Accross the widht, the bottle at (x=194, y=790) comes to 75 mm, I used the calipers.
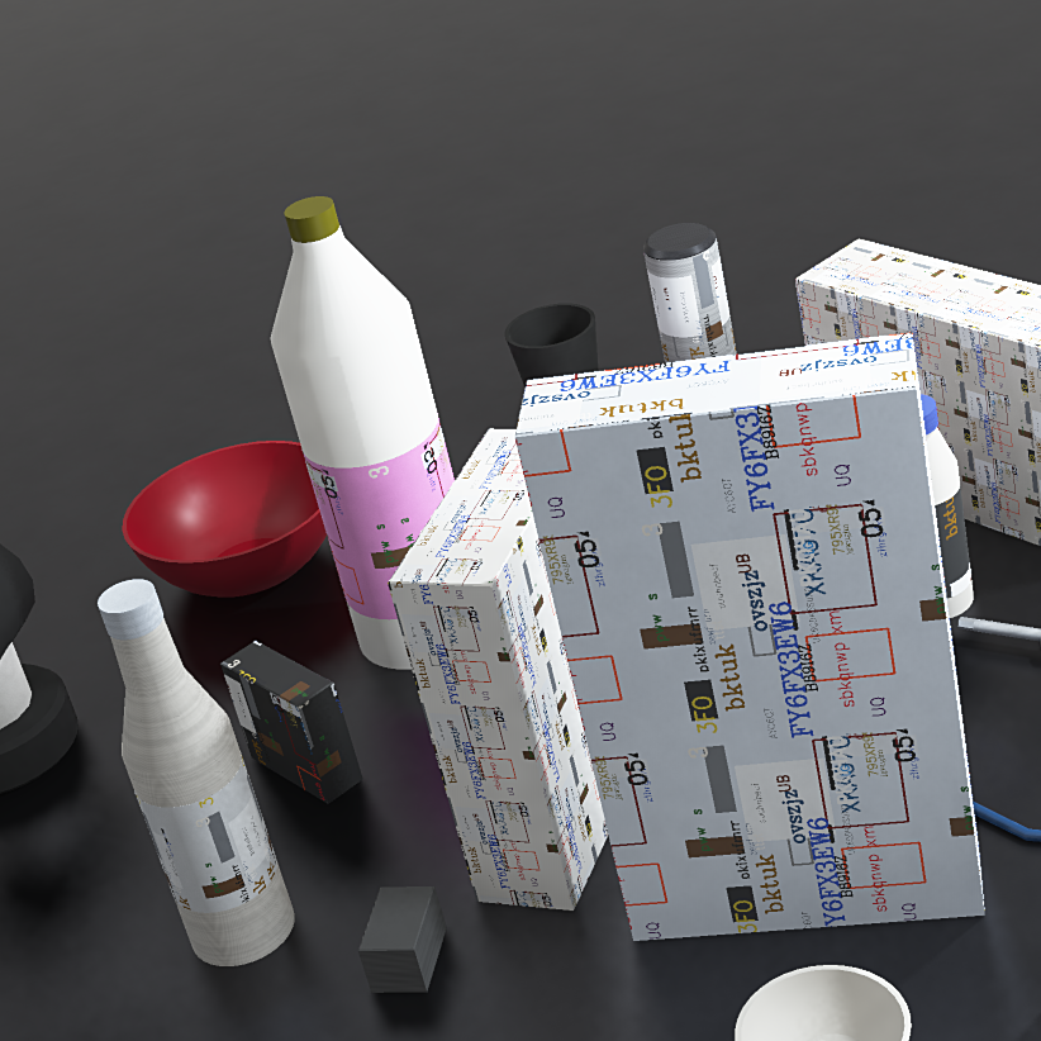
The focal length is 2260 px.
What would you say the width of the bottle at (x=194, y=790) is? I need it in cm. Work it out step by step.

True size ≈ 7.5 cm (from the question)
No estimate is needed, so the answer is 7.5 cm.
